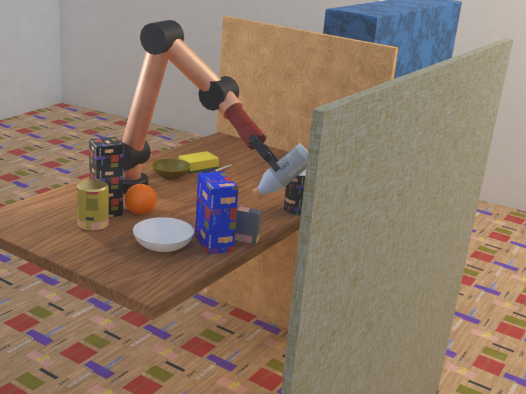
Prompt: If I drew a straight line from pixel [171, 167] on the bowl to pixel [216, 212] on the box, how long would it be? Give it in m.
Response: 0.56

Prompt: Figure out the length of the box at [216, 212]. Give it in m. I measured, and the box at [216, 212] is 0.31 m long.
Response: 0.31

